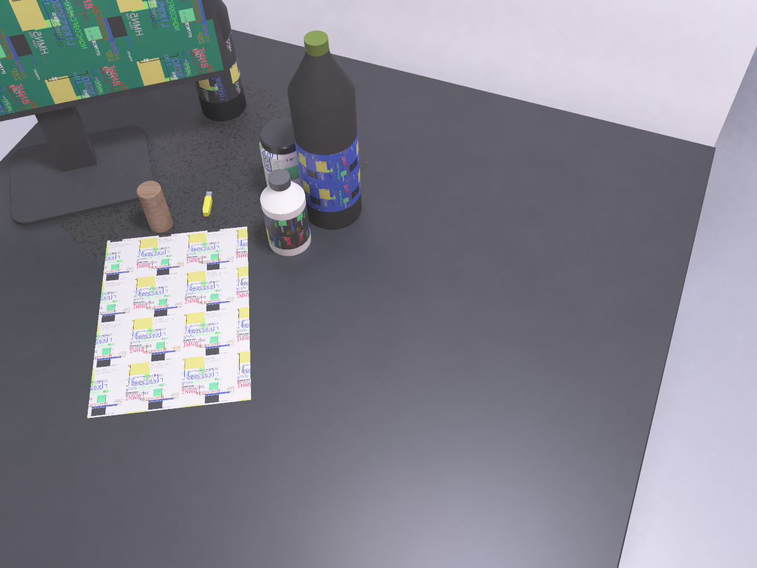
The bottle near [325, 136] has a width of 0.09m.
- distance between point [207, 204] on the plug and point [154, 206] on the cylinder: 0.09m
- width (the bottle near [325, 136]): 0.09m
